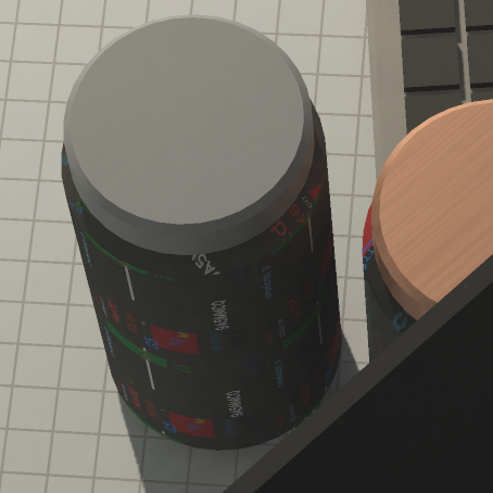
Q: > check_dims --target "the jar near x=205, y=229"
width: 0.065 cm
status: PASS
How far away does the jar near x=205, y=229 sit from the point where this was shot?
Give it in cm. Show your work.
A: 0.065 cm can't be right, so I'll go by the picture.
Physical size ≈ 6.5 cm
Endpoints: (82, 263), (329, 201)
Size in the image = √((329 − 82)² + (263 − 201)²) = 255 px
Focal length ≈ 3050 px
Distance from the camera = focal length × physical size ÷ size in the image = 3050 × 6.5 ÷ 255 = 77.7 cm
